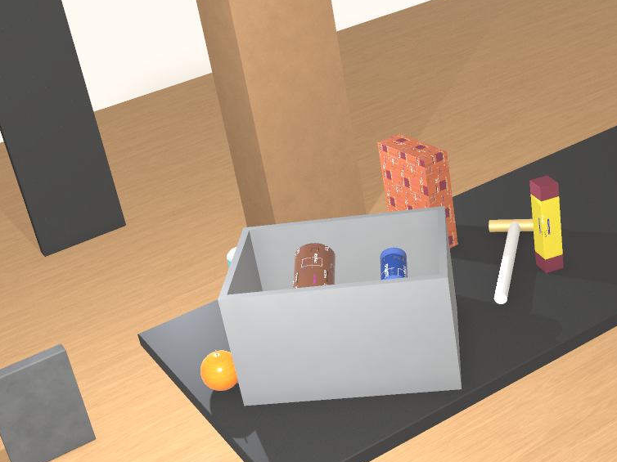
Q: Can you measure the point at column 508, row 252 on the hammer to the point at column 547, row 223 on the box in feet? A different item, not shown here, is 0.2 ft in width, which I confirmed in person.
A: 0.4
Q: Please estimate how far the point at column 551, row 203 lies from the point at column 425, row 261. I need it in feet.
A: 0.9
